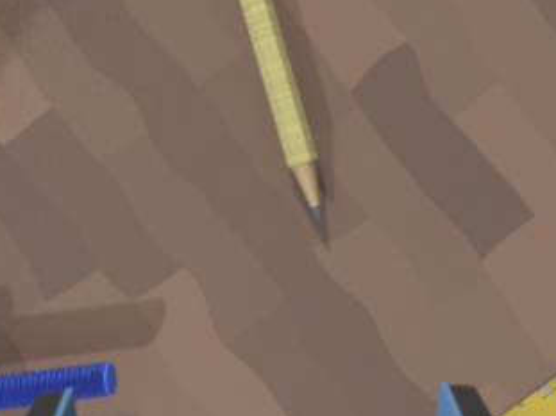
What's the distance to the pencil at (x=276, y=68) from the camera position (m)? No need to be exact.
0.21

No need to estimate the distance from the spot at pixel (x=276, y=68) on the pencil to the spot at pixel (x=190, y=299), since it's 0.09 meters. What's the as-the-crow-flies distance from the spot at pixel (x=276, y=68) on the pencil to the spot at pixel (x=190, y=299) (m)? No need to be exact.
0.09

